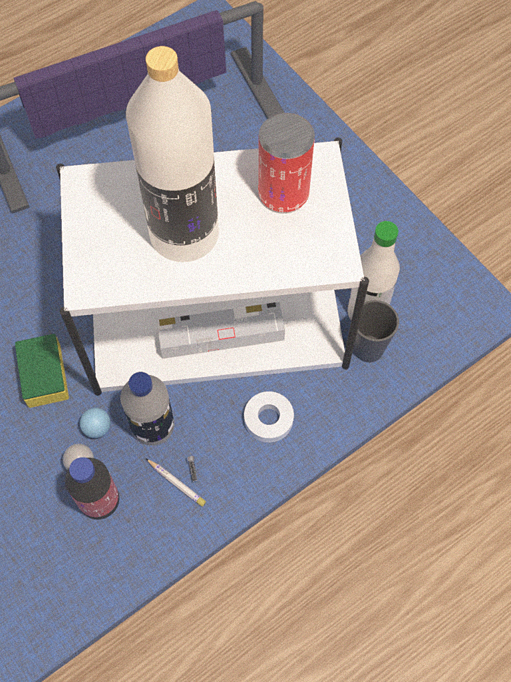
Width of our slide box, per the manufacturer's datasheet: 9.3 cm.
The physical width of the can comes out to 6.4 cm.
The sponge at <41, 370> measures 6.4 cm across.
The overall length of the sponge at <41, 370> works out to 9.8 cm.
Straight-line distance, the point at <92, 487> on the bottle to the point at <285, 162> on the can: 47.4 cm.
